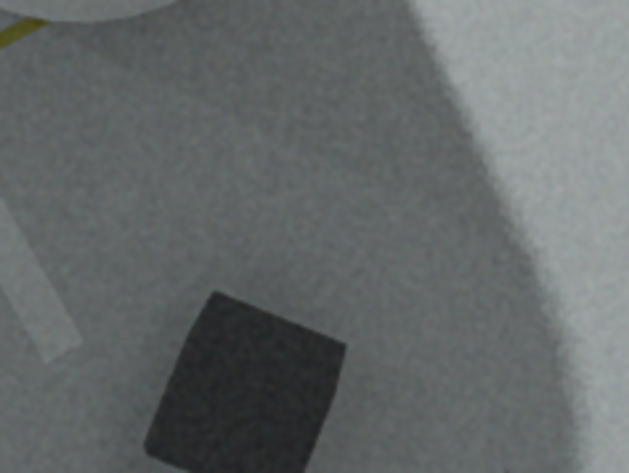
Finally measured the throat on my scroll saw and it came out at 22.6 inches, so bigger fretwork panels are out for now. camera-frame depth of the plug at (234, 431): 5.1 inches.
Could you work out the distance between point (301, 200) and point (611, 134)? 1.6 inches.
